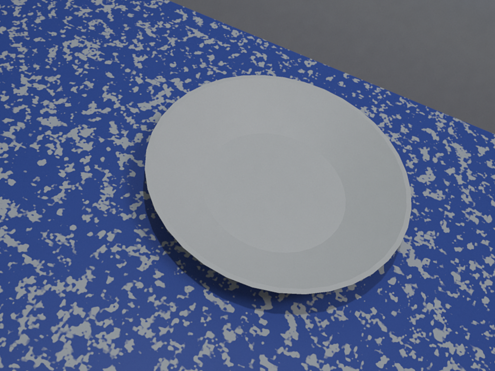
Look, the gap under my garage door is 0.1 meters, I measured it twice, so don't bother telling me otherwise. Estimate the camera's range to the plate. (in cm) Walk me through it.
Real span ≈ 16.0 cm
Endpoints: (150, 135), (405, 233)
Span in pixels = √((405 − 150)² + (233 − 135)²) = 273 px
Focal length ≈ 610 px
Depth = focal length × real span ÷ span in pixels = 610 × 16.0 ÷ 273 = 35.8 cm
